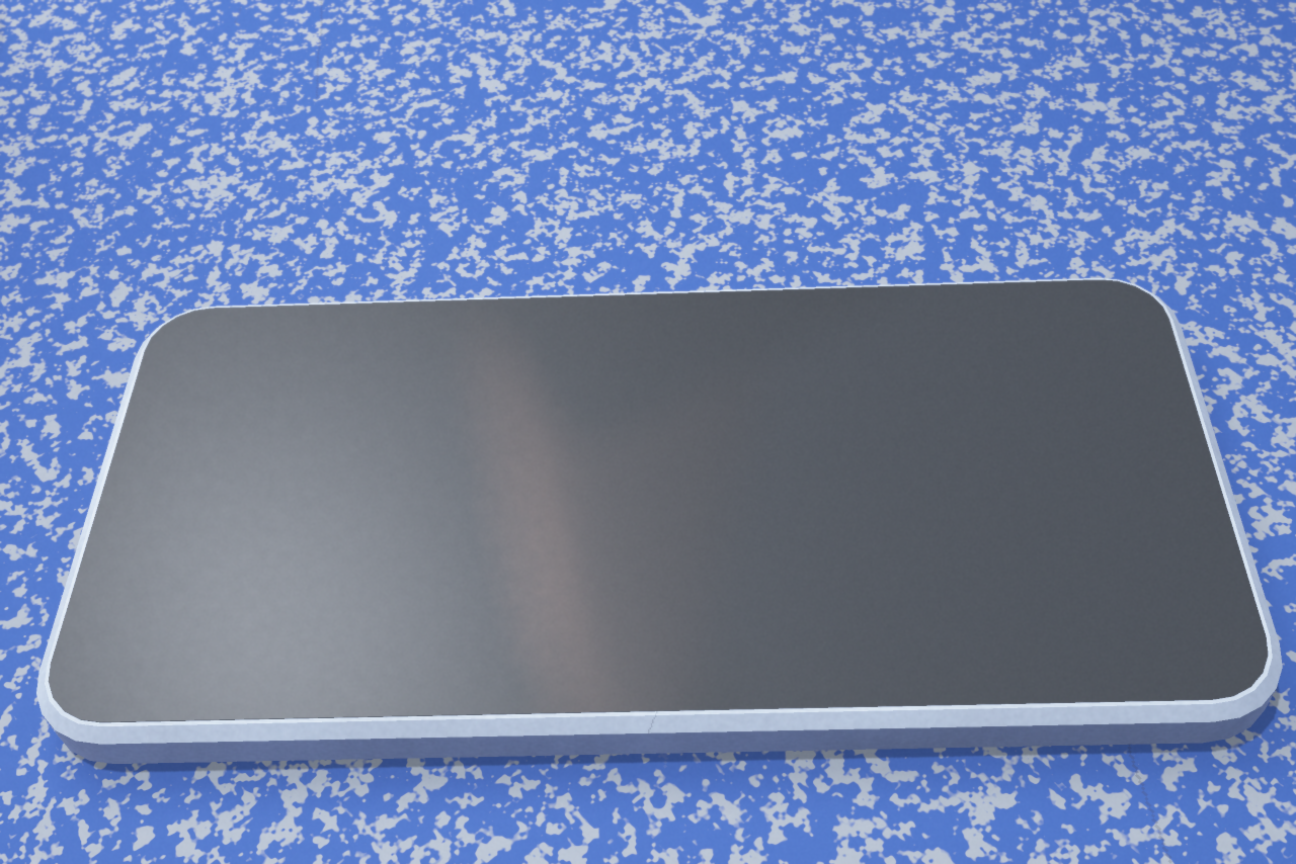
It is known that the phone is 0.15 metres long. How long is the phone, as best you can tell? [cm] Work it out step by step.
True span ≈ 15.0 cm (as stated)
No estimate is needed, so the answer is 15.0 cm.
